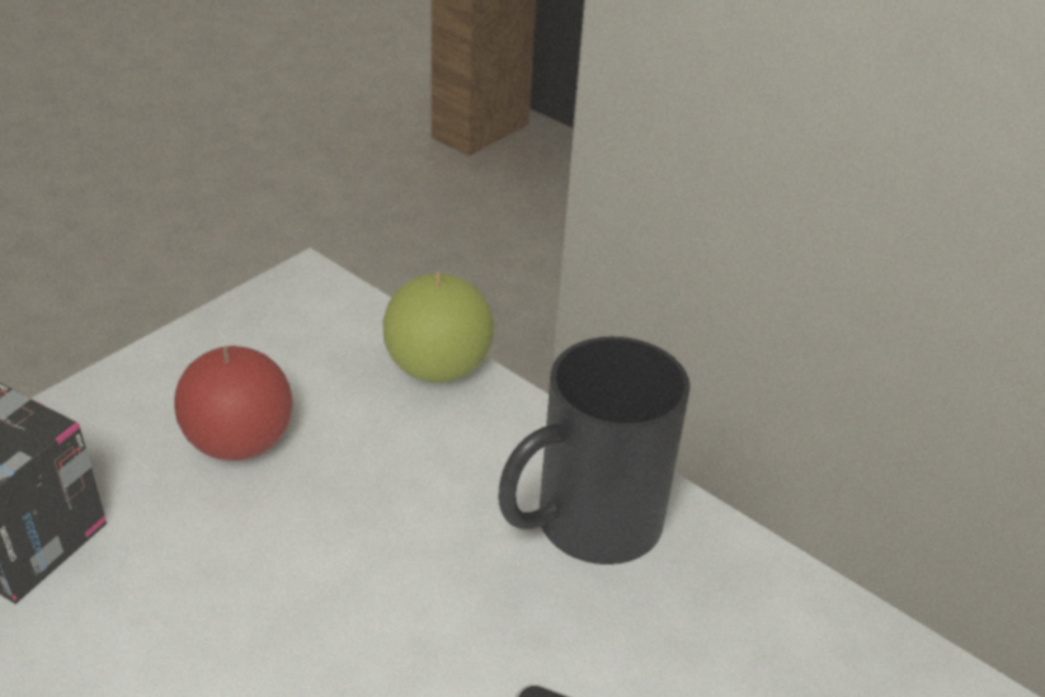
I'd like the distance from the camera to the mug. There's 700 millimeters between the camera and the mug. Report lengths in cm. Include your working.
Distance from the camera = 70.0 cm (given)
There's nothing to calculate: the depth is 70.0 cm.
